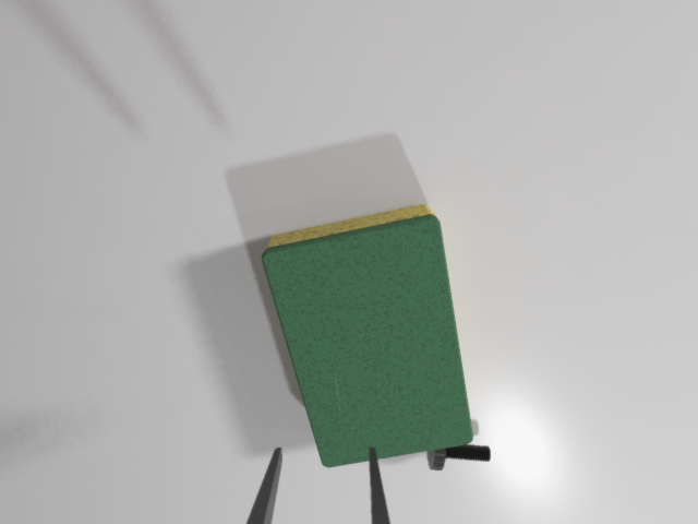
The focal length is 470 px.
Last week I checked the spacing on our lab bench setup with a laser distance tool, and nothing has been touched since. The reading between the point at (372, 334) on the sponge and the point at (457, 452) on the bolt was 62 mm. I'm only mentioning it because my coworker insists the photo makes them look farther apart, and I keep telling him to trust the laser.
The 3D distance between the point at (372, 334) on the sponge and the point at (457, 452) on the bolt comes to 62 mm.
